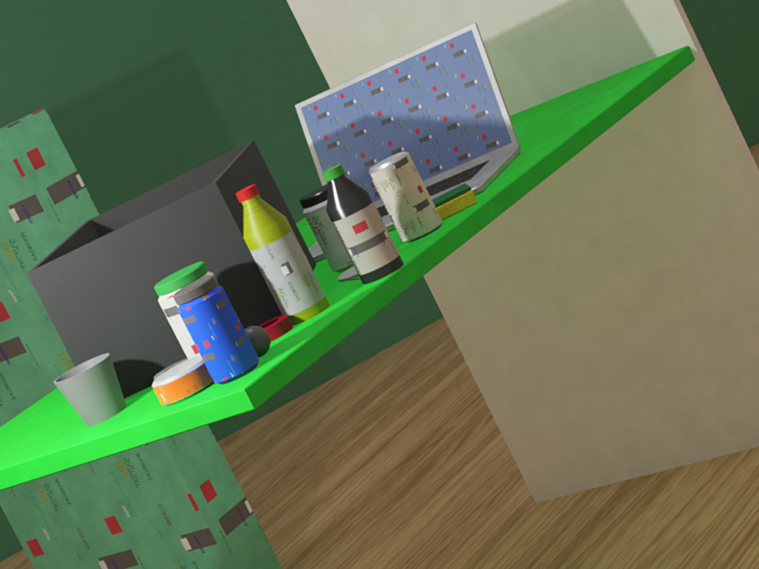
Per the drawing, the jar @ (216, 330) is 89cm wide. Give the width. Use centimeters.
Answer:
That 89cm doesn't fit this picture. I'd estimate 6cm.
